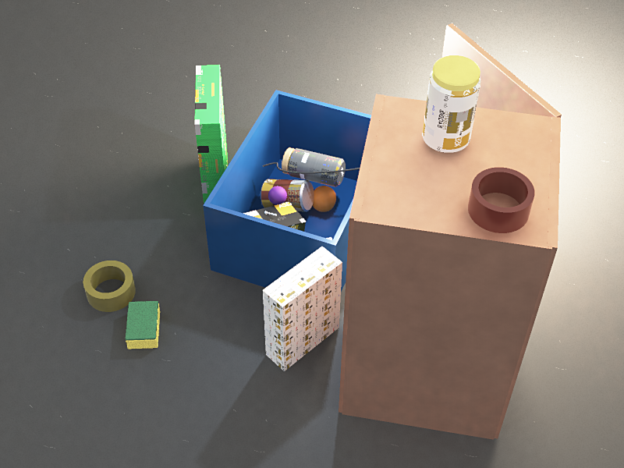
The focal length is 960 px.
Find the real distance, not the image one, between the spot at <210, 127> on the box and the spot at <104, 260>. 0.41 m
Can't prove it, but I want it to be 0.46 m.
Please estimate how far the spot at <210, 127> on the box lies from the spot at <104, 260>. 0.41 m
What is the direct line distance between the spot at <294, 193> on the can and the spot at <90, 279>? 0.5 m
